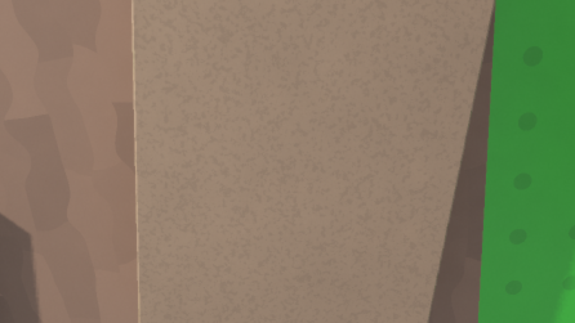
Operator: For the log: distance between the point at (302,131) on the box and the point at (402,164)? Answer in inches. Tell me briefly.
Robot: Just about 1.3 inches.
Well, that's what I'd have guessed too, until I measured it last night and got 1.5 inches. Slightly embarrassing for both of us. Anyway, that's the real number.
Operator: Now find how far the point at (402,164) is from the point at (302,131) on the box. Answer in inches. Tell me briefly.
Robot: 1.5 inches
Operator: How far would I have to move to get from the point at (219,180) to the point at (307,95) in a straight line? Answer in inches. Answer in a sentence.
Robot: I get 1.7 inches.
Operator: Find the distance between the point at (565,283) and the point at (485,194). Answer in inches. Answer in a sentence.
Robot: I get 2.4 inches.
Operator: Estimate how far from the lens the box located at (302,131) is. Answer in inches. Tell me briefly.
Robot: 6.6 inches.
